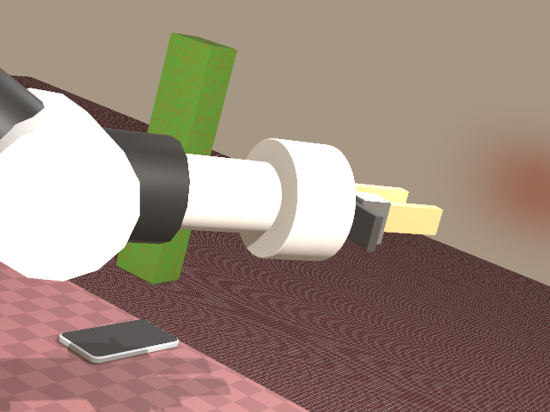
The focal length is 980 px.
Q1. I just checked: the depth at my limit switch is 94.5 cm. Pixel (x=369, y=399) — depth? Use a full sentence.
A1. The distance between the lens and pixel (x=369, y=399) is 305.5 cm.

